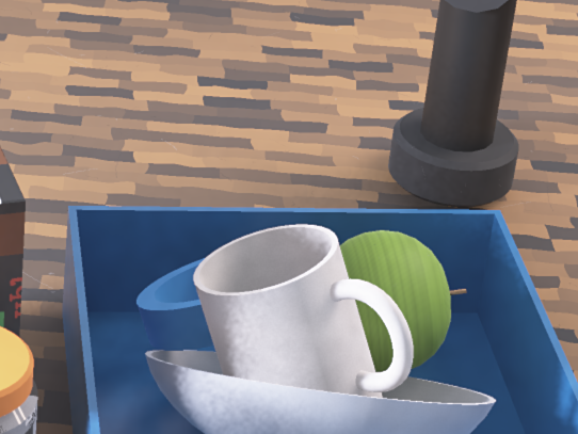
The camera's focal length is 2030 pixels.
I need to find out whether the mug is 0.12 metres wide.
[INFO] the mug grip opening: 0.106 metres
